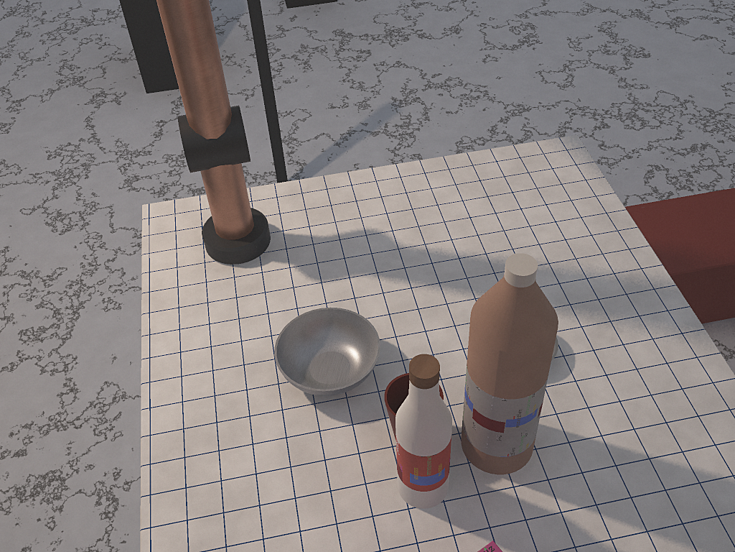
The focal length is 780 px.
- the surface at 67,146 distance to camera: 293 centimetres
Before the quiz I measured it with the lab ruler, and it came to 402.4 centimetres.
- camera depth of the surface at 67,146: 402.4 centimetres
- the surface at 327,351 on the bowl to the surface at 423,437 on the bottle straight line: 40.5 centimetres
